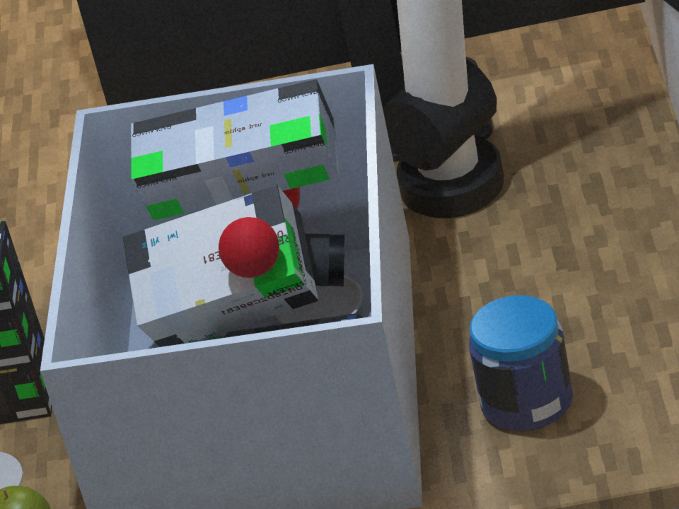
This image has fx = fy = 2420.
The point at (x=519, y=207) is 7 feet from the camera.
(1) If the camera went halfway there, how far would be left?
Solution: 3.5 feet
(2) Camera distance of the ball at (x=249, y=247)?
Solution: 6.2 feet
